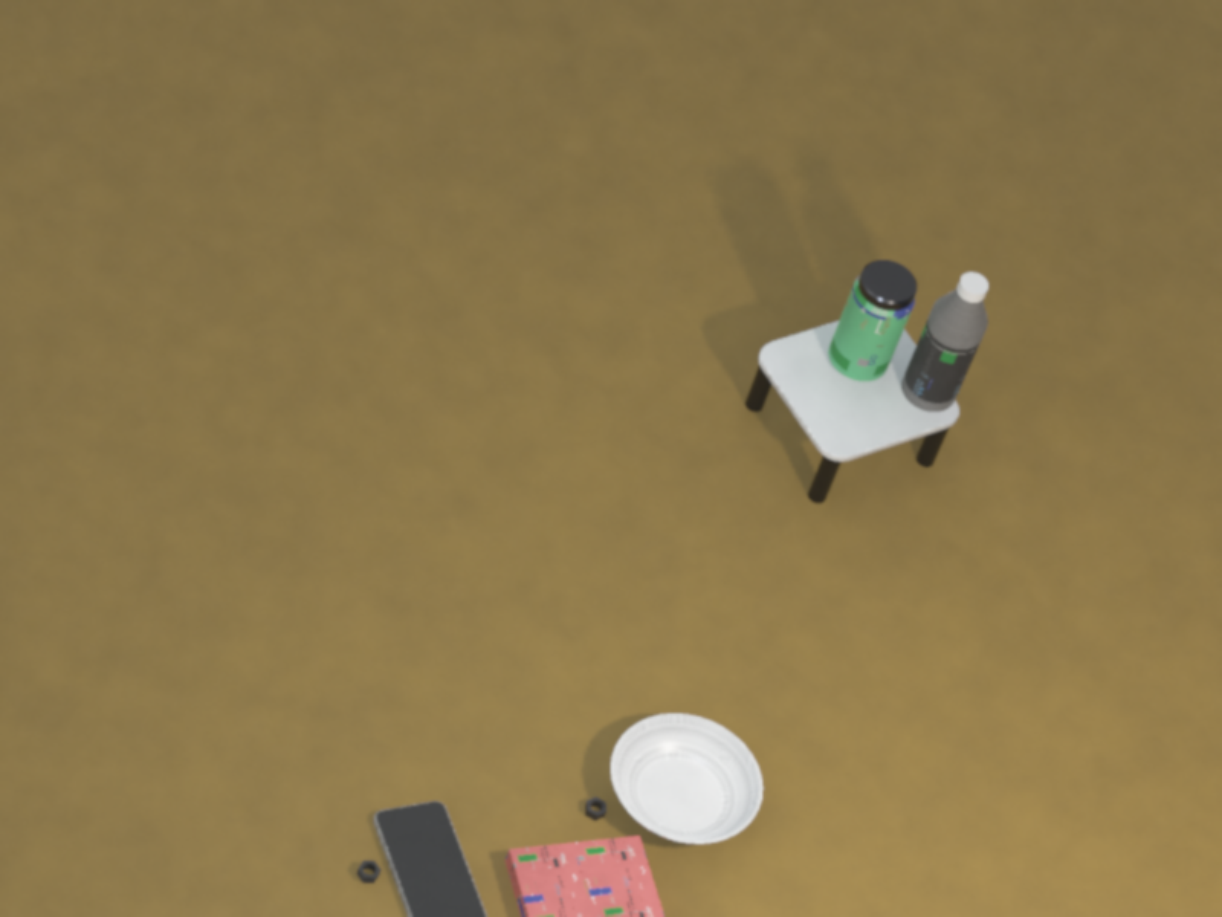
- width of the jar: 0.06 metres.
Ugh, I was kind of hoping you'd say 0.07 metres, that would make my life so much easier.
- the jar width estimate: 0.06 metres.
